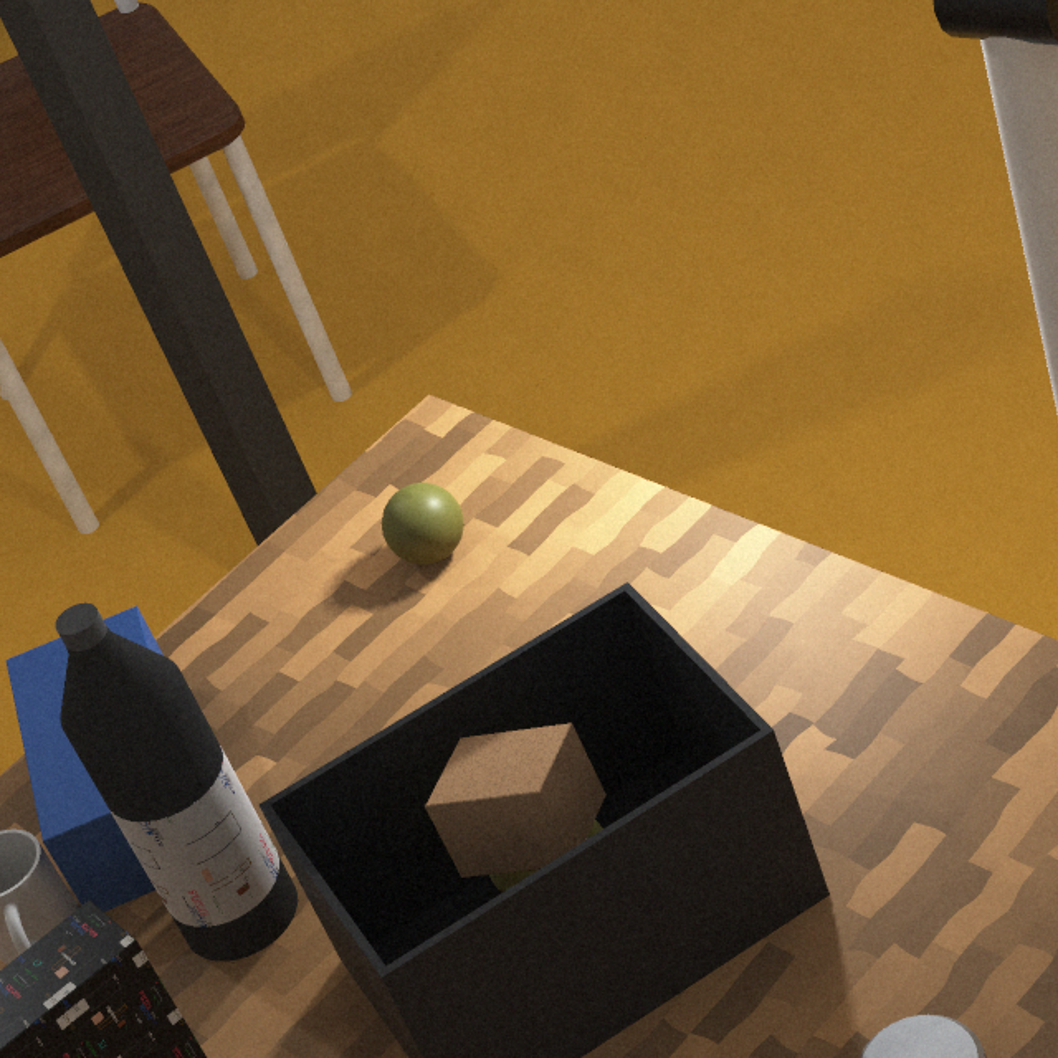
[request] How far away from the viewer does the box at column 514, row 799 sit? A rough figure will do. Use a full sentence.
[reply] The distance between the lens and the box at column 514, row 799 is 188 cm.
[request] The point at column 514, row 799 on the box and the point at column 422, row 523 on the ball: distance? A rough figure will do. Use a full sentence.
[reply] Measured point to point, the point at column 514, row 799 on the box and the point at column 422, row 523 on the ball are 47 cm apart.
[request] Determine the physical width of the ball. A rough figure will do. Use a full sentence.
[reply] The physical width of the ball comes out to 7 cm.
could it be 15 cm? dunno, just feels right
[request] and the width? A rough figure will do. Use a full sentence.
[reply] The span of the ball from edge to edge is 7 cm.
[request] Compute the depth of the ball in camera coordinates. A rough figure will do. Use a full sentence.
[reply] The camera sees the ball at a depth of 229 cm.
